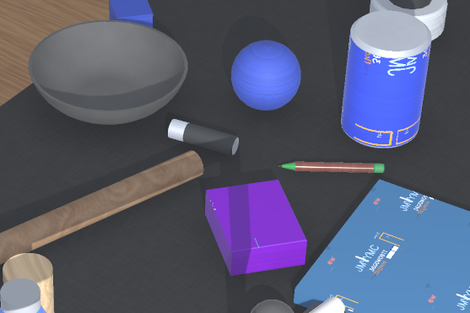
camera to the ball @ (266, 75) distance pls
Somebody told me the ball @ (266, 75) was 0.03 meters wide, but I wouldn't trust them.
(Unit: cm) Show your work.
Physical size ~ 6.5 cm
Edges: (231, 75), (300, 75)
Apparent size = 300 - 231 = 69 px
Focal length ~ 1740 px
Distance = focal length * physical size / apparent size = 1740 * 6.5 / 69 = 163.9 cm
